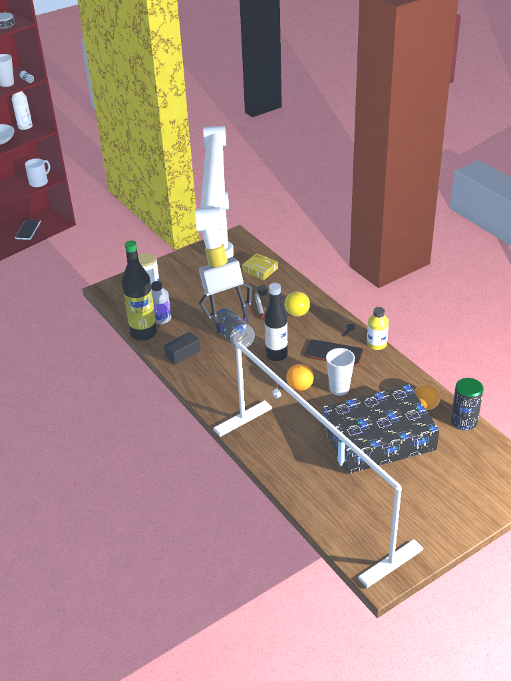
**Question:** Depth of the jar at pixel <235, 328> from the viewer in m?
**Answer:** 2.31 metres

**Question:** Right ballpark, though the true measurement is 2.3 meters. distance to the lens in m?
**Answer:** 2.3 metres

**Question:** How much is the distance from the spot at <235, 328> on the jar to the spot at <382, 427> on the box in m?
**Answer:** 0.44 metres

